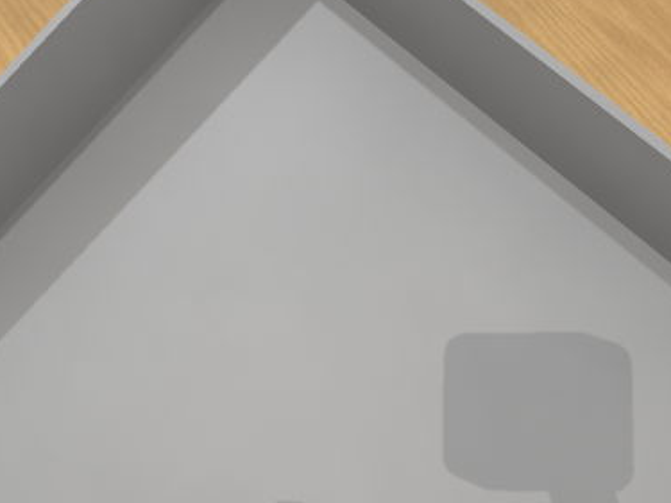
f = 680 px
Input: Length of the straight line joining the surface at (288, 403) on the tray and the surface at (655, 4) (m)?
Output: 0.145m.
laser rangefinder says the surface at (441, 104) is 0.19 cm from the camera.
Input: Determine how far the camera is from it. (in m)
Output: It looks closer to 0.191m, so I'd double-check that 0.19 cm.
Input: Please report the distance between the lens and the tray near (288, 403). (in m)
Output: 0.176m.
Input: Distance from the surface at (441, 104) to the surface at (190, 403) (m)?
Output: 0.106m.
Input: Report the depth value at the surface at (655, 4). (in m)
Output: 0.196m.
